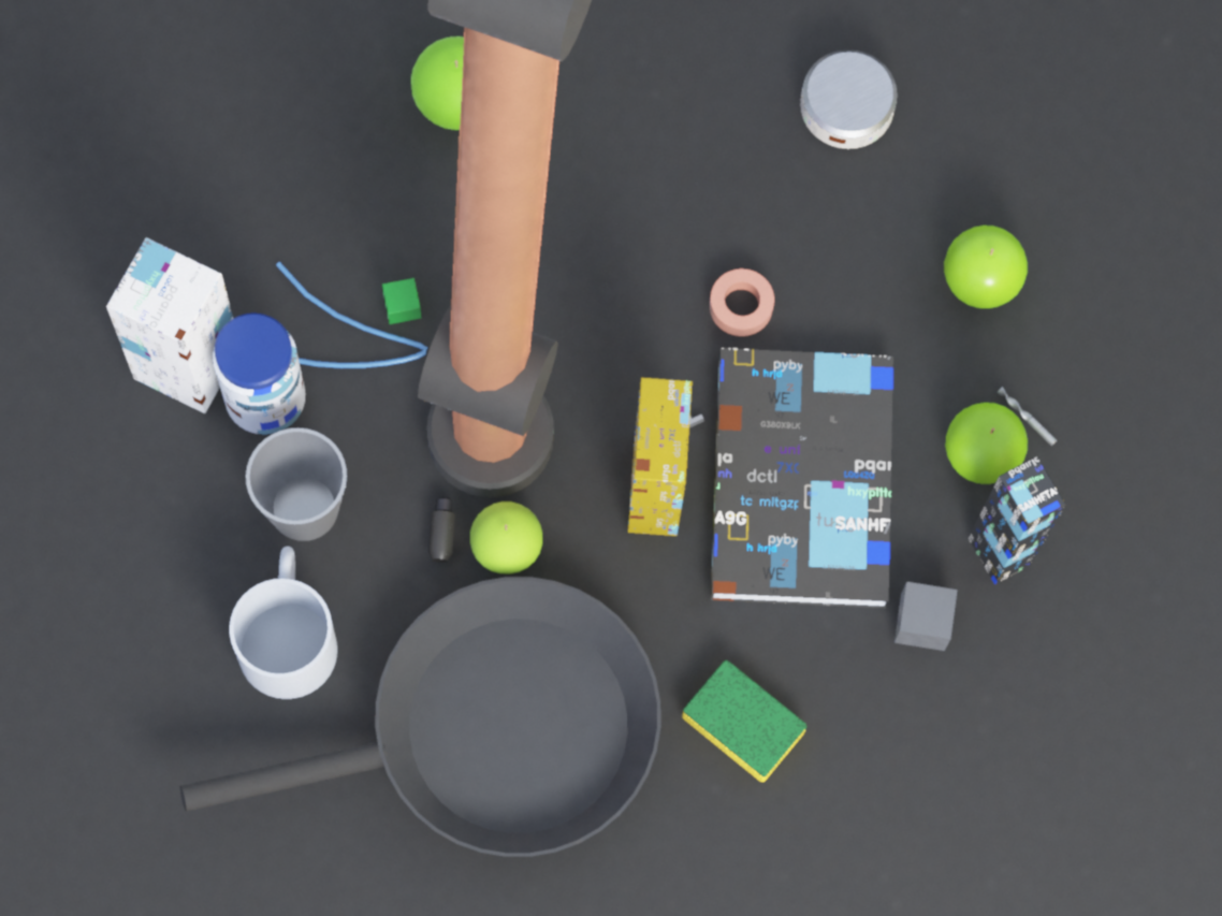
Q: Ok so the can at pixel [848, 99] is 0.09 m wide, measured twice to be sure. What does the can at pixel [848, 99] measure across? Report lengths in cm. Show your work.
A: Actual size: about 9.0 cm, as given
So the width is 9.0 cm.
